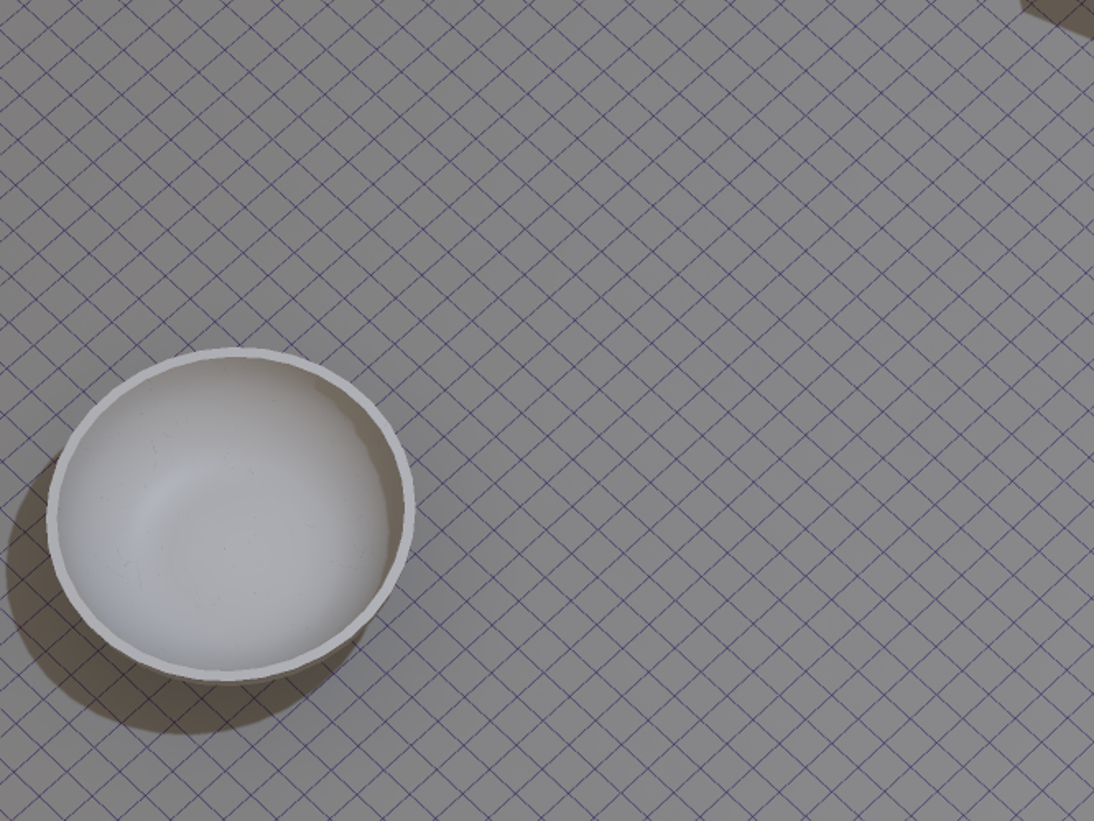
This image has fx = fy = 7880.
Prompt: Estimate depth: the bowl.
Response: 224 cm.

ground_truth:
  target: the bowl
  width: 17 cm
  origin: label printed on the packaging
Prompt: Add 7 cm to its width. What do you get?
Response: 24 cm.

